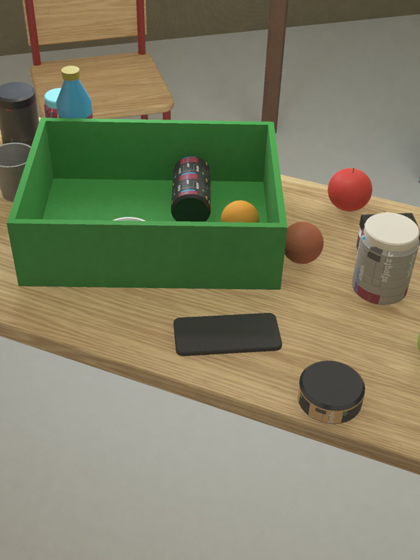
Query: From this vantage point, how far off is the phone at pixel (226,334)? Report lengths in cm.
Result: Depth: 109.2 cm.
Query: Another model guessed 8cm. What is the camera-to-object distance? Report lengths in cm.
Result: 109.2 cm.
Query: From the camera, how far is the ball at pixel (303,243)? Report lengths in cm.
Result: Somewhere near 118 cm.
